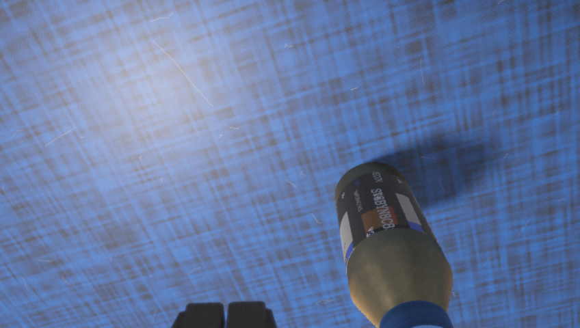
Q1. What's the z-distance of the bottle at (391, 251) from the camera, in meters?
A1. The bottle at (391, 251) is at a depth of 0.186 m.

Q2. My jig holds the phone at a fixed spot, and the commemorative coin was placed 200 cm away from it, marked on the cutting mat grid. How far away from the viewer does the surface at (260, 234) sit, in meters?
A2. The surface at (260, 234) is at a depth of 0.292 m.

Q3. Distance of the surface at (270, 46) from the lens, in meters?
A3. The distance from the camera to the surface at (270, 46) is 0.235 m.

